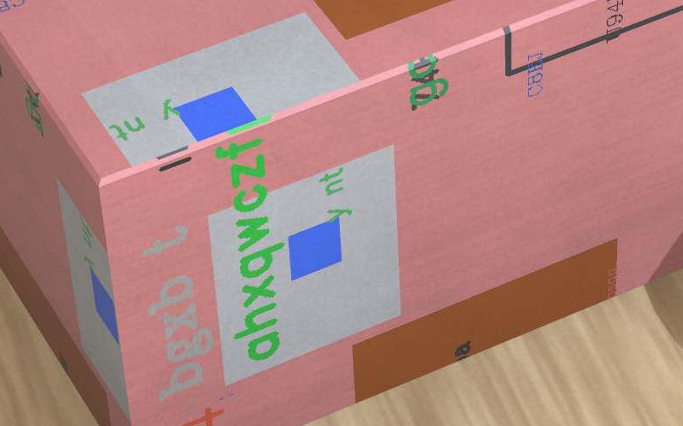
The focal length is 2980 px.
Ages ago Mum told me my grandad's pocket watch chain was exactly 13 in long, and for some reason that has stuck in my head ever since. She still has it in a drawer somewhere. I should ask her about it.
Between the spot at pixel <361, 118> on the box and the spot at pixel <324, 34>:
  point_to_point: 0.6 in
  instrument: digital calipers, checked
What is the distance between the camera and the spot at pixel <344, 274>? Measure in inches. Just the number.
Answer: 19.2
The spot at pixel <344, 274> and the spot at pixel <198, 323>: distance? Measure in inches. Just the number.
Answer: 1
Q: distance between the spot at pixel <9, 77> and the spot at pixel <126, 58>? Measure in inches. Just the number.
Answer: 0.8
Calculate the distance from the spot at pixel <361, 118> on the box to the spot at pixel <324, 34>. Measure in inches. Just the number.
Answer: 0.6
